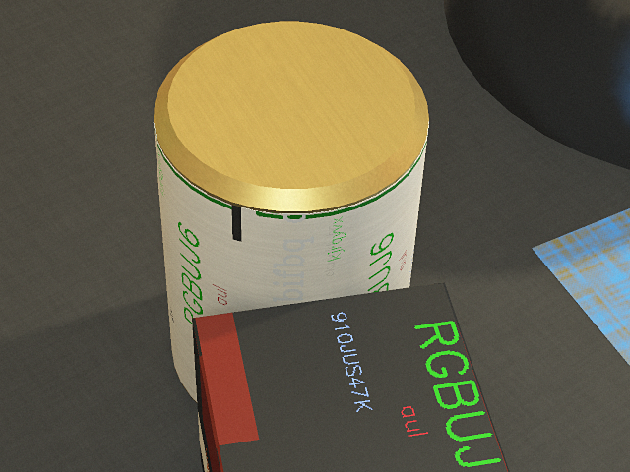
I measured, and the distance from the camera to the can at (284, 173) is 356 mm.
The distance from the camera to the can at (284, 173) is 356 mm.
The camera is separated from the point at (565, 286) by 477 mm.
